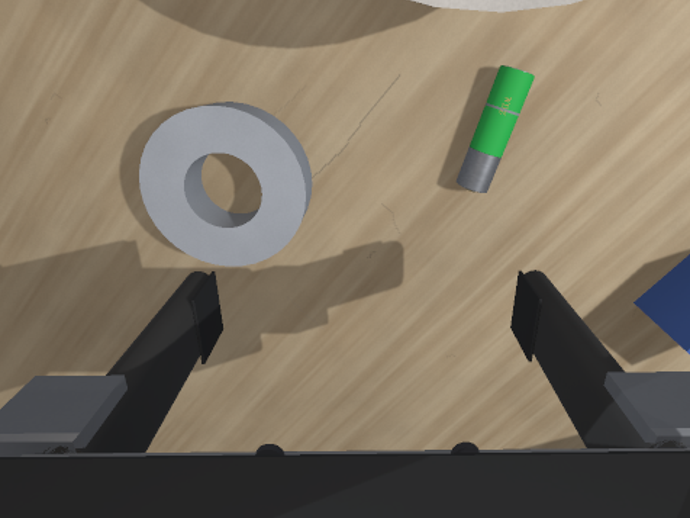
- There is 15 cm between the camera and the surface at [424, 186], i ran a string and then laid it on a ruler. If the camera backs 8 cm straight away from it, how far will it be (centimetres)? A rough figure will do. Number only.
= 23
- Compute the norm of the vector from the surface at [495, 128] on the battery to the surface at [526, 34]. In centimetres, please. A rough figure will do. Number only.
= 3
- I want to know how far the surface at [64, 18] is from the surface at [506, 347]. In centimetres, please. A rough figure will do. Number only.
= 19
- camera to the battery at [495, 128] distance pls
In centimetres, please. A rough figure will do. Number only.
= 13
